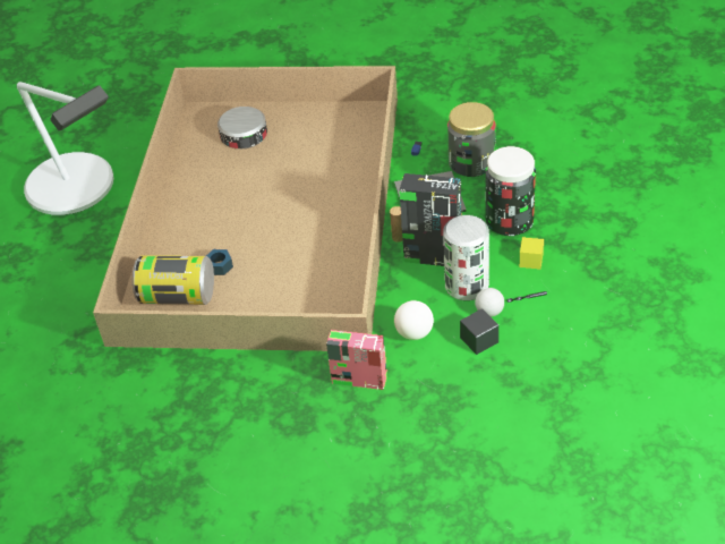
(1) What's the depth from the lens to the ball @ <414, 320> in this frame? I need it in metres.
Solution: Its depth is about 1.7 m.
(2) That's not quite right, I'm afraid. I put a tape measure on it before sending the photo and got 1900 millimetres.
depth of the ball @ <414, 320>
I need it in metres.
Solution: It's 1.9 m.
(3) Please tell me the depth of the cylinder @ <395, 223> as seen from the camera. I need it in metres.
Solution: 2.08 m.
